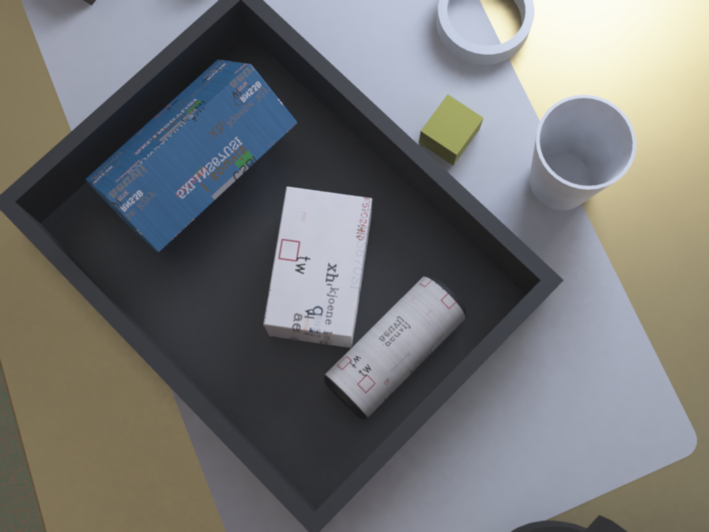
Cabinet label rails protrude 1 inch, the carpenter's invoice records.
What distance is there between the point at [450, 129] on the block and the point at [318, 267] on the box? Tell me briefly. Roughly 7.4 inches.
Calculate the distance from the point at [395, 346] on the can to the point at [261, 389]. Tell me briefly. Somewhere around 5.3 inches.
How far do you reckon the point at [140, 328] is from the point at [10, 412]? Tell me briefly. Around 29.8 inches, point to point.
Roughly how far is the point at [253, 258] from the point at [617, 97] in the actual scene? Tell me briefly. Around 15.2 inches.
